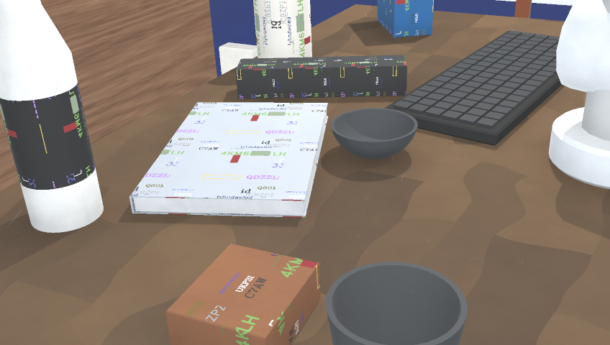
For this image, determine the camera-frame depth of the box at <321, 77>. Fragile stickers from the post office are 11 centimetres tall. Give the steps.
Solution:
Actual size ≈ 20.1 cm
Opposite edges: (236, 79), (406, 75)
Apparent size = √((406 - 236)² + (79 - 75)²) = 170 px
Focal length ≈ 660 px
Distance from the camera = focal length × actual size / apparent size = 660 × 20.1 / 170 = 78.0 cm
